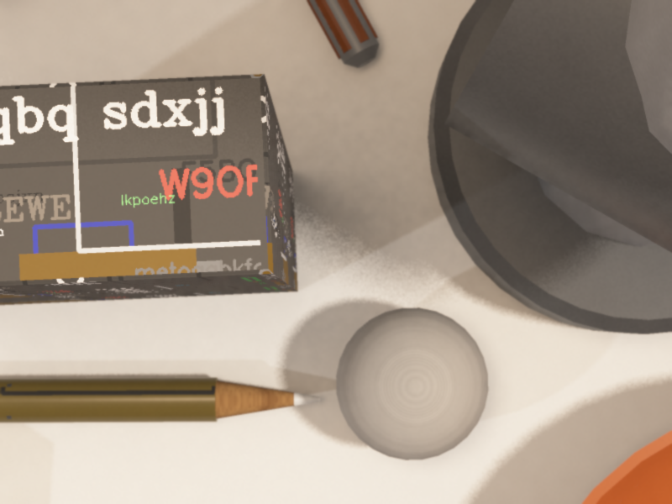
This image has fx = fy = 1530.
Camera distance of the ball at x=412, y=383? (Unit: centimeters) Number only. 40.8
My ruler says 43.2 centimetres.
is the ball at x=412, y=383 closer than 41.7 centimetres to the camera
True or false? false
